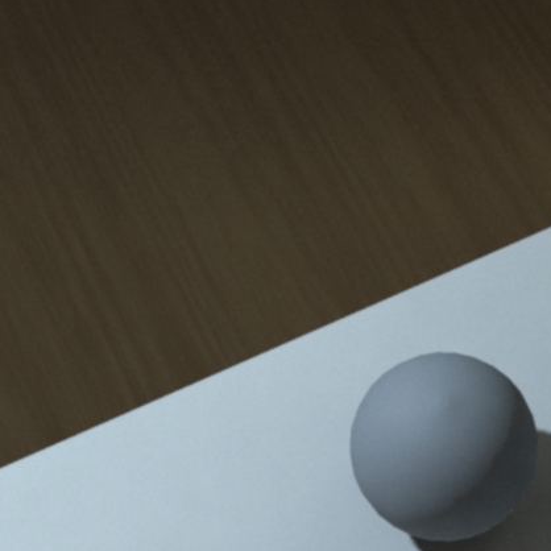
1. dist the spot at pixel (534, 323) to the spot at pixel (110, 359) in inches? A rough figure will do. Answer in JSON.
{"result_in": 35}
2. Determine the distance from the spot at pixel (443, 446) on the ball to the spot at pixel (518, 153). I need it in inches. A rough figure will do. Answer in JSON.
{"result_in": 39}
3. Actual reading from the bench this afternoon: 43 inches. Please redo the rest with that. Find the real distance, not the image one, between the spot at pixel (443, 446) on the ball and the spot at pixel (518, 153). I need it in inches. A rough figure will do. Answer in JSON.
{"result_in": 43}
